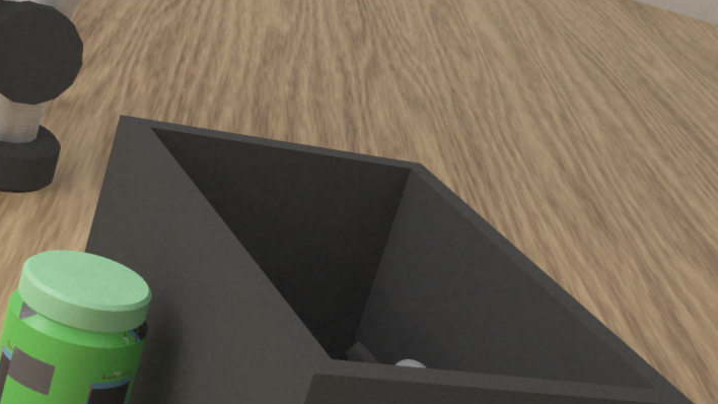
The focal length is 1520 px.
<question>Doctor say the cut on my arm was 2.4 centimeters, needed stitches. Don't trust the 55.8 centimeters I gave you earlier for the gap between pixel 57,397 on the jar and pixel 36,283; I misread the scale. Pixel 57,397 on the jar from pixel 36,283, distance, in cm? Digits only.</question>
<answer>5.5</answer>
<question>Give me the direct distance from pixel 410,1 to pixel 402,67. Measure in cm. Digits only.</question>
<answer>52</answer>
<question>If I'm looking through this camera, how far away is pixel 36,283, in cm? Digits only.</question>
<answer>69.9</answer>
